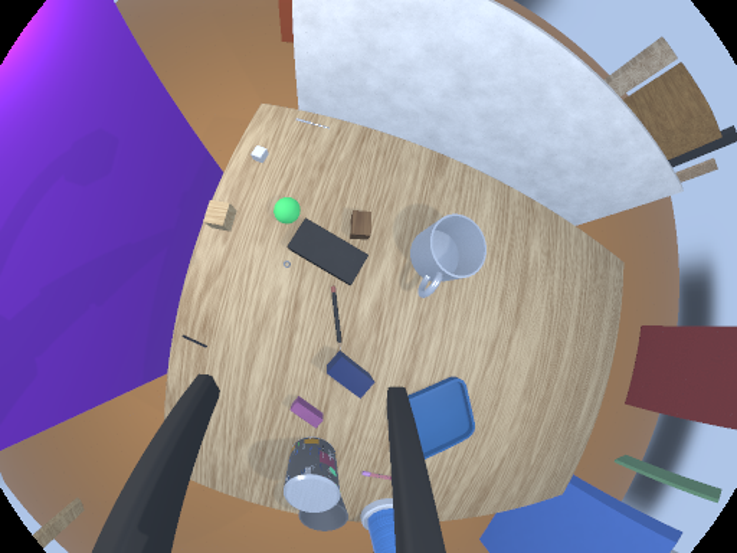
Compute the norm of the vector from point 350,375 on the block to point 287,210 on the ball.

24 cm

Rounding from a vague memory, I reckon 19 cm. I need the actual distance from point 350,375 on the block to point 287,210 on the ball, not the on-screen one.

24 cm

